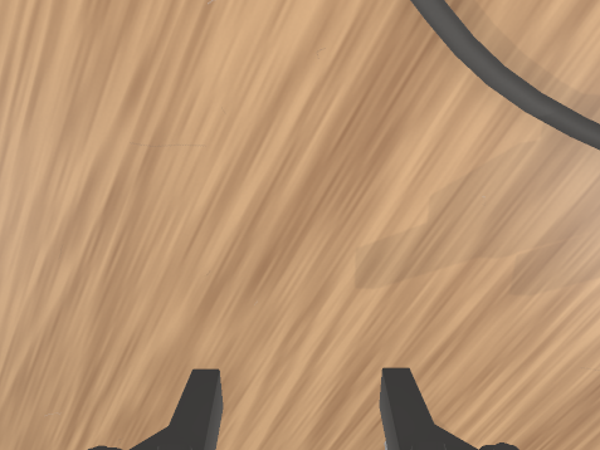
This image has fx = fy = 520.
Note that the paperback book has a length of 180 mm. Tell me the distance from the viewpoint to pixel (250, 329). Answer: Approx. 166 mm
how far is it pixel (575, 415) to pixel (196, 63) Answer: Approx. 165 mm
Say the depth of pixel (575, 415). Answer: Approx. 175 mm
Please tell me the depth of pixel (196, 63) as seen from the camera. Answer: Approx. 132 mm
